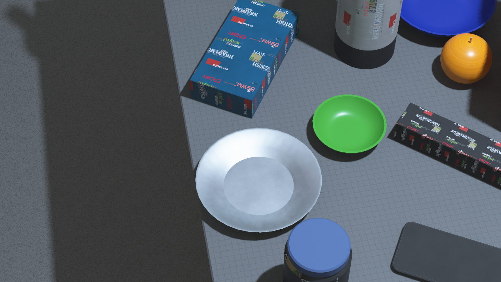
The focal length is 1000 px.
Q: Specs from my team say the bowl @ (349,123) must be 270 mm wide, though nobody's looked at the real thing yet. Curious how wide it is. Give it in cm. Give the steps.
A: Distance from the camera ≈ 133.4 cm
Edge pixels: (312, 123), (386, 123)
Size in pixels = 386 − 312 = 74 px
Real size = distance from the camera × size in pixels / focal length = 133.4 × 74 / 1000 = 9.9 cm
